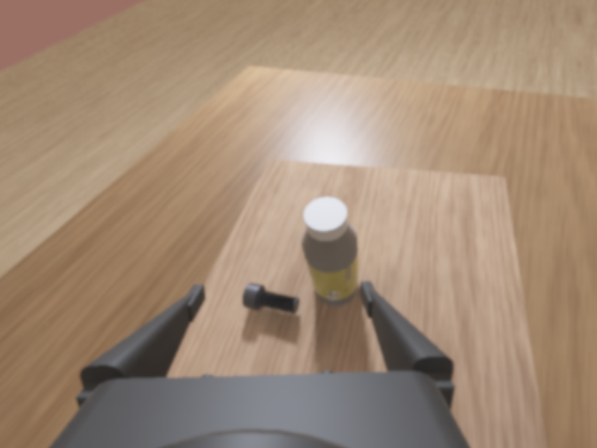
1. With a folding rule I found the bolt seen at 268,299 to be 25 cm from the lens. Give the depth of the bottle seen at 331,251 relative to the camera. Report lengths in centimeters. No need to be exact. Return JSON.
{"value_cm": 19}
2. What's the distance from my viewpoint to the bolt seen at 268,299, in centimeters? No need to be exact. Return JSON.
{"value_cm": 25}
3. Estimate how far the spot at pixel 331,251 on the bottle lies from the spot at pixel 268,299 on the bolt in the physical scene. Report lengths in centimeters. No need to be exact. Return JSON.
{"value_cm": 9}
